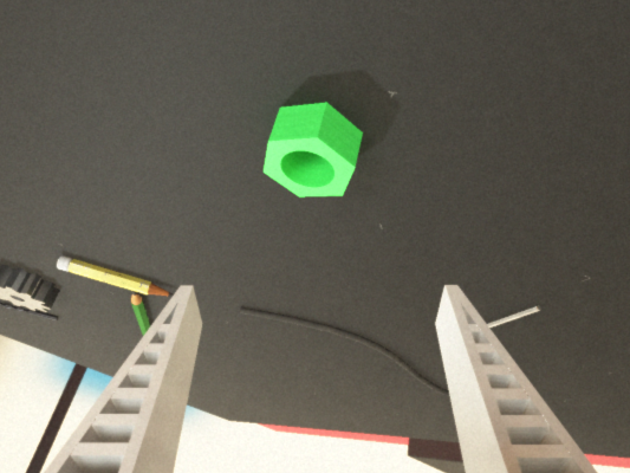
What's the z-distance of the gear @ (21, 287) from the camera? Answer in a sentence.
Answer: I'd say 40.2 centimeters.
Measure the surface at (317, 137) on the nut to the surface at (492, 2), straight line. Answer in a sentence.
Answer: It comes to 6.4 centimeters.
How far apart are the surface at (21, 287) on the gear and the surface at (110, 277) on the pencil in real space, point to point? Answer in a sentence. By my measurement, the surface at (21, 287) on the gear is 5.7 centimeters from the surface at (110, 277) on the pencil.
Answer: That's given as 5.7 centimeters.
